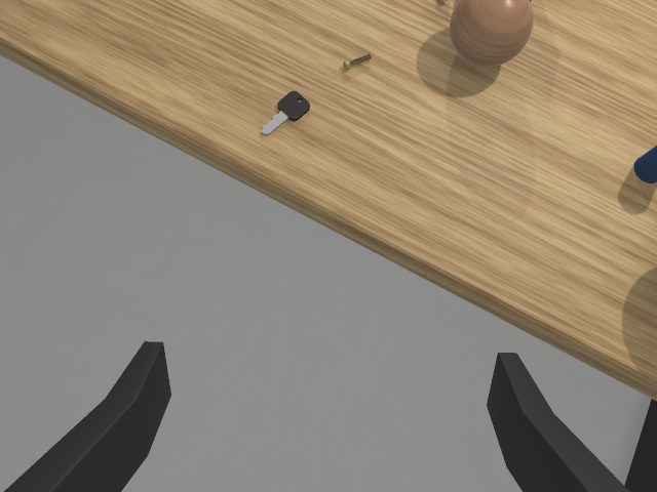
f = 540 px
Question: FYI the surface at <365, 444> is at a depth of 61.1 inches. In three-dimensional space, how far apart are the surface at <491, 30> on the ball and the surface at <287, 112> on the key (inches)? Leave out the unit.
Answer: 7.7

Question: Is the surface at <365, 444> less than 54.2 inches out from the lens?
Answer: No.

